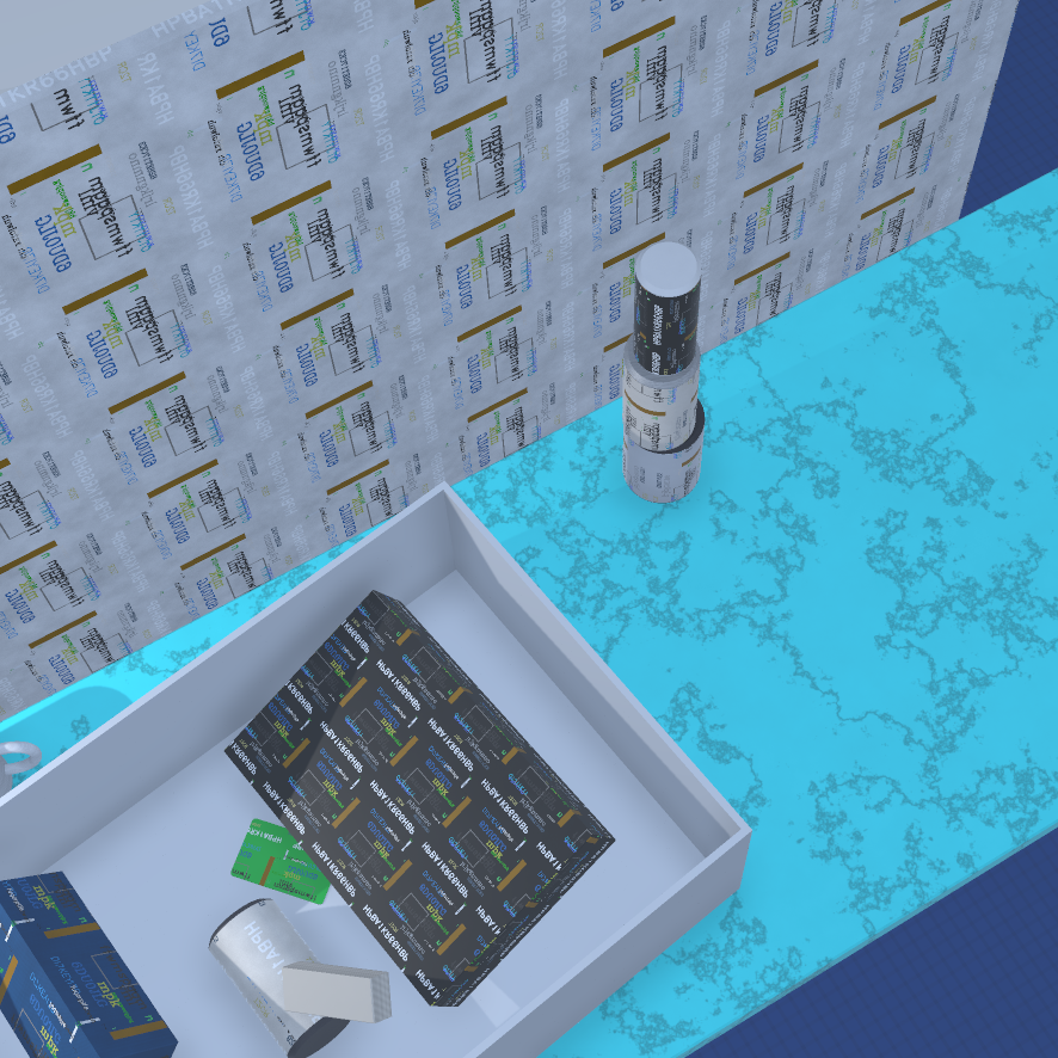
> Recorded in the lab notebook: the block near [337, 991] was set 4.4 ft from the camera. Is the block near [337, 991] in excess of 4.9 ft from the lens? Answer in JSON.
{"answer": false}
